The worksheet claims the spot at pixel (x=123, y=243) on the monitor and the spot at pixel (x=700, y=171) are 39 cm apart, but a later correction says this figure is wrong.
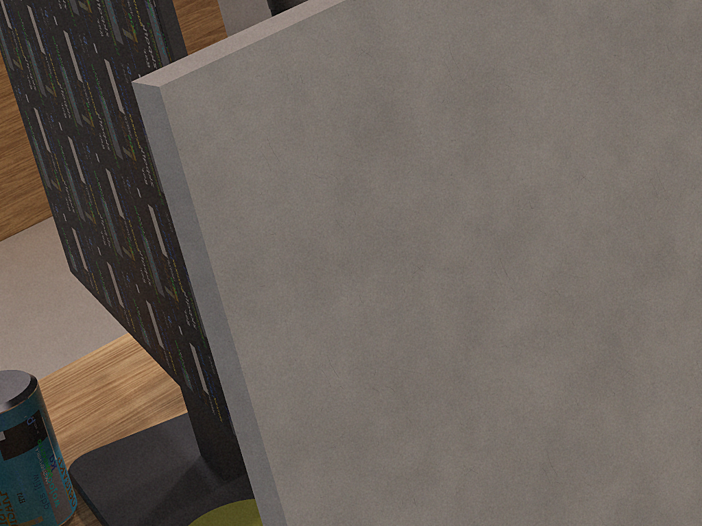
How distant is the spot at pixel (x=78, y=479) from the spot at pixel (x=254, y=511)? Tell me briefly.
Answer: About 37.7 cm apart.
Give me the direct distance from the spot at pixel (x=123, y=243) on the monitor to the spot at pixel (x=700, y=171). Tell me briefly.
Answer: About 66.1 cm apart.
